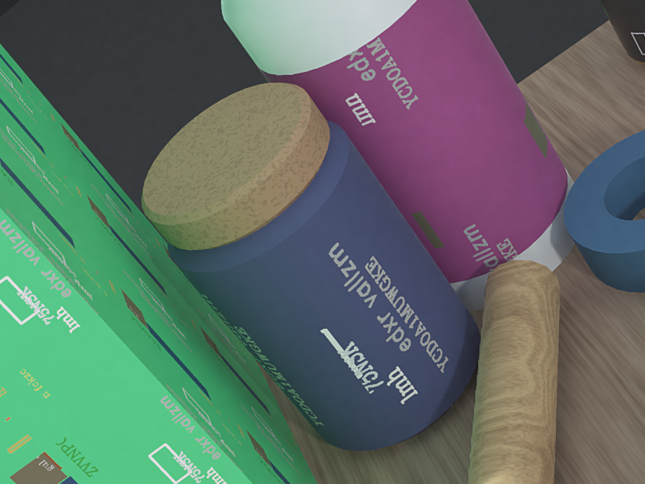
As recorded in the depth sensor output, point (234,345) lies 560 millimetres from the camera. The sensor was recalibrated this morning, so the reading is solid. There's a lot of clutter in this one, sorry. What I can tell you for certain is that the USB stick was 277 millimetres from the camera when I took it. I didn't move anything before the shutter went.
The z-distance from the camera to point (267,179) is 435 millimetres.
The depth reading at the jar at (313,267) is 450 millimetres.
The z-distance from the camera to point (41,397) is 361 millimetres.
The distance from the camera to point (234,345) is 560 millimetres.
